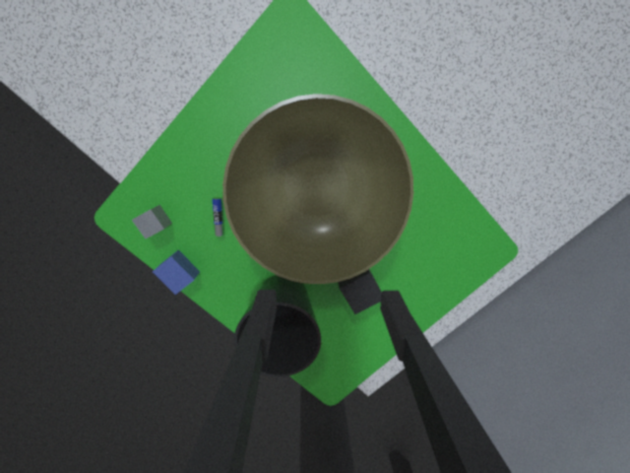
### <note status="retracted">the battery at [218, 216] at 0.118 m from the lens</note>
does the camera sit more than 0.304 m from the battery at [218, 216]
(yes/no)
Yes.

